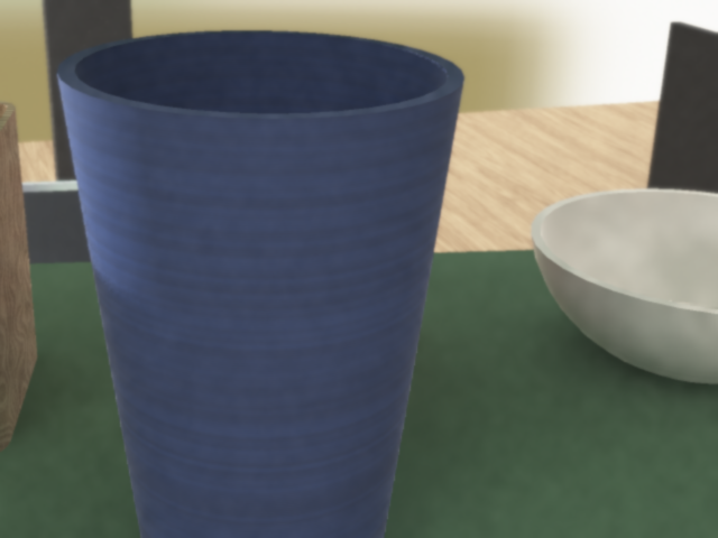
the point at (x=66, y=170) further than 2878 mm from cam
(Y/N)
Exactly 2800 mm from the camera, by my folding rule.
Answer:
N
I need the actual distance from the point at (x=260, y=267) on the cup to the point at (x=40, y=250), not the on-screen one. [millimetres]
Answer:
969
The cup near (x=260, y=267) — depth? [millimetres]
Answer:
167
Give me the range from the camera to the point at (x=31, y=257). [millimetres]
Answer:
1087
